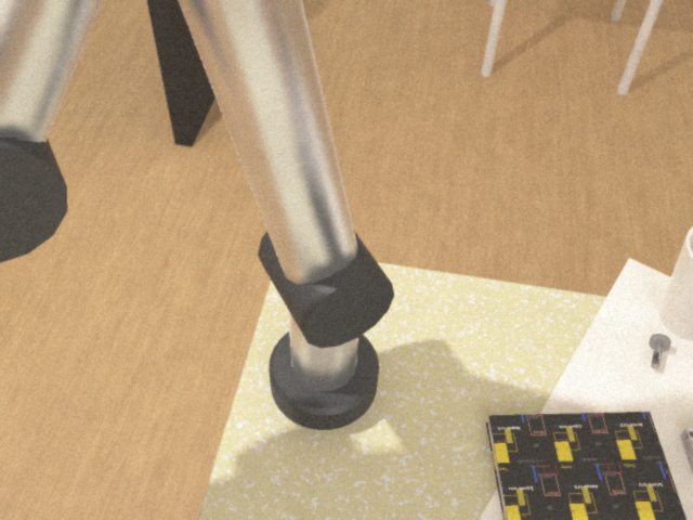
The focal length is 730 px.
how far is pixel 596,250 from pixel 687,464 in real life 1.083 meters
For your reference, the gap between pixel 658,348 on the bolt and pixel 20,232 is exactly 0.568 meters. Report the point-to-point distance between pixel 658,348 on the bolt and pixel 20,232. 0.568 meters
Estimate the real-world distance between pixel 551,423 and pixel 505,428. 0.042 meters
